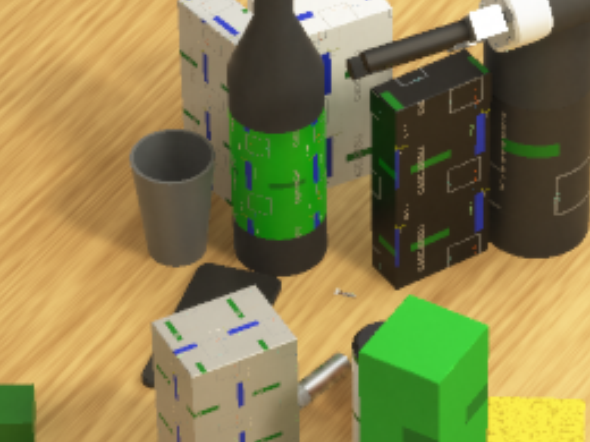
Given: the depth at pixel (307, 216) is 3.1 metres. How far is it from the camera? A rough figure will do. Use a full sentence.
Measured from the camera, pixel (307, 216) is 3.1 metres away.
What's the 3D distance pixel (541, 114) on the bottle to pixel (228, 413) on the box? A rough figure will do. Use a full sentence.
The distance from pixel (541, 114) on the bottle to pixel (228, 413) on the box is 0.4 metres.
